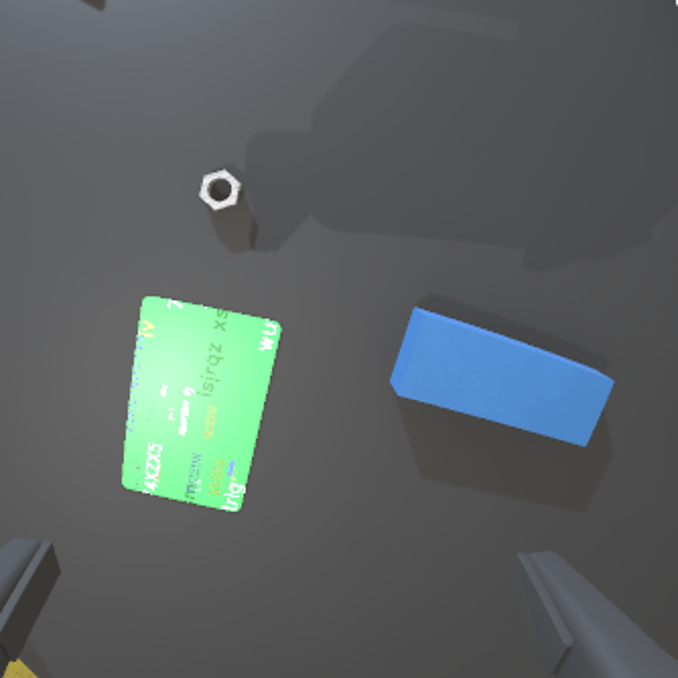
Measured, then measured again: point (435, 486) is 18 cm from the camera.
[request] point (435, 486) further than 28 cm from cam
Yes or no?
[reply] no
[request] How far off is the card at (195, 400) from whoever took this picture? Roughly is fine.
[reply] ~16 cm
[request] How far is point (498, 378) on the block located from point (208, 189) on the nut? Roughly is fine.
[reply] ~11 cm
